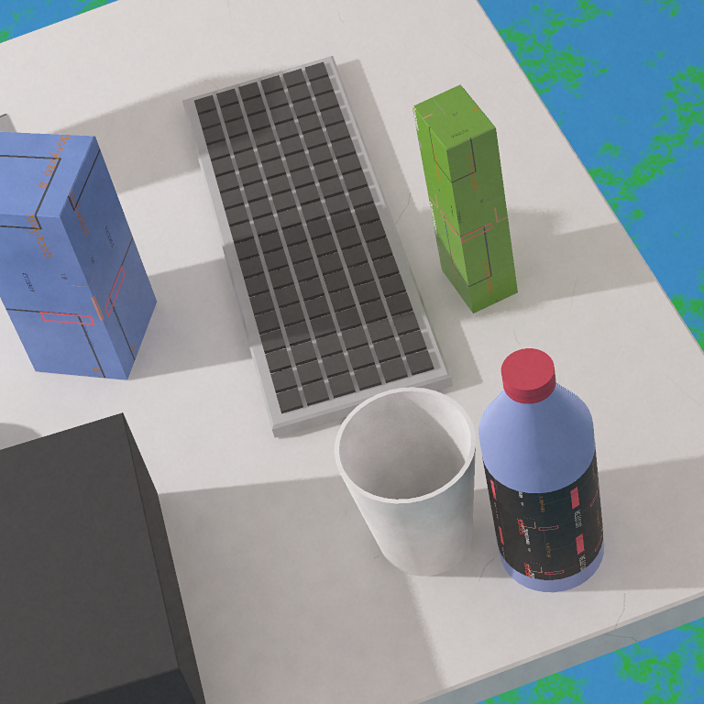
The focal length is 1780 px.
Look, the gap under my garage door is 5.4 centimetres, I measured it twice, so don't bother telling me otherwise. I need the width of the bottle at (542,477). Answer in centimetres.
The true width of the bottle at (542,477) is 6.6 centimetres.
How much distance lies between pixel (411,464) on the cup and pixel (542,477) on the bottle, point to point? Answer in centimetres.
Taking depth into account, pixel (411,464) on the cup and pixel (542,477) on the bottle are 14.9 centimetres apart.
